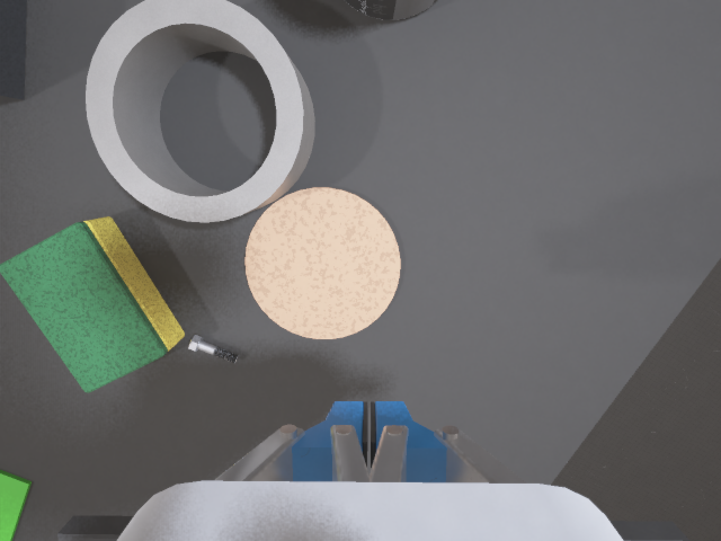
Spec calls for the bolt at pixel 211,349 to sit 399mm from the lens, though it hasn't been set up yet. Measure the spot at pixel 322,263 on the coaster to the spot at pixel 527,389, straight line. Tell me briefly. About 156mm, straight-line.
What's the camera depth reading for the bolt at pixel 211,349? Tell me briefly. 274mm, roughly.
